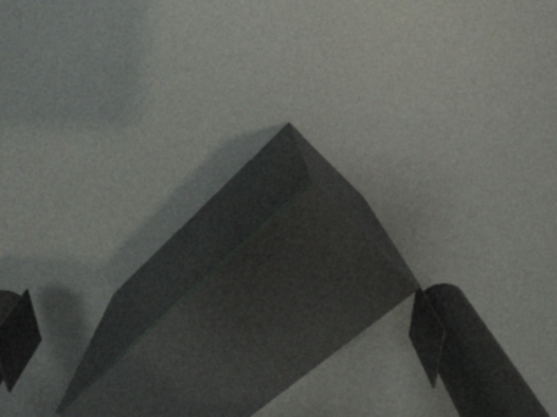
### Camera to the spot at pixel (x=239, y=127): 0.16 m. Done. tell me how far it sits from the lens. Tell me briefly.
The camera is 0.16 m from the spot at pixel (x=239, y=127).

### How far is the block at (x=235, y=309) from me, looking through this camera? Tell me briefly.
0.115 m.

